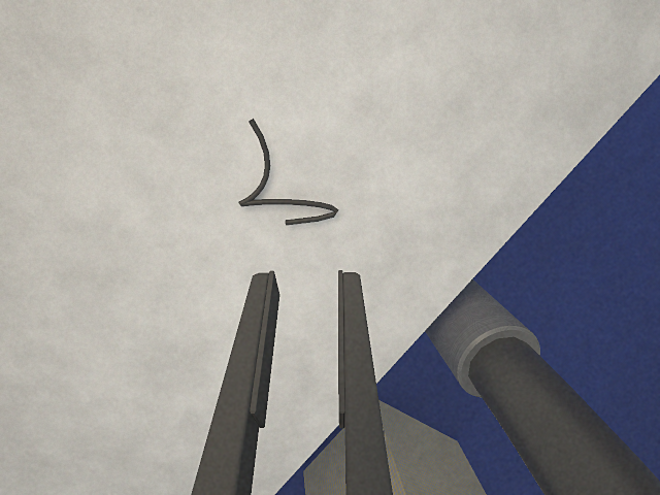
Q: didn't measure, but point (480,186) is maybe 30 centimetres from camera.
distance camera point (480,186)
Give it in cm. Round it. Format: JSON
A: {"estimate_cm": 32}
